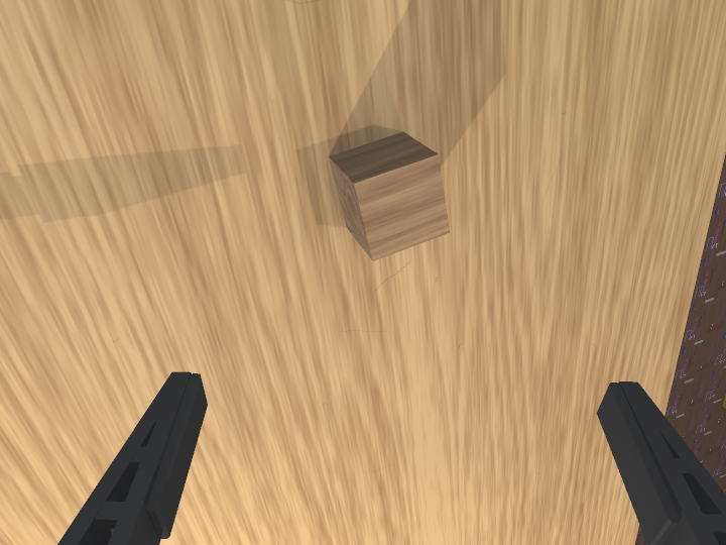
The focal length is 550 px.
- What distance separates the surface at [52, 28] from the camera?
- 18 centimetres
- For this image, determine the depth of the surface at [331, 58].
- 22 centimetres
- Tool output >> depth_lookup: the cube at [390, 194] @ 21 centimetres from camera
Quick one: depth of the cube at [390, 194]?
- 21 centimetres
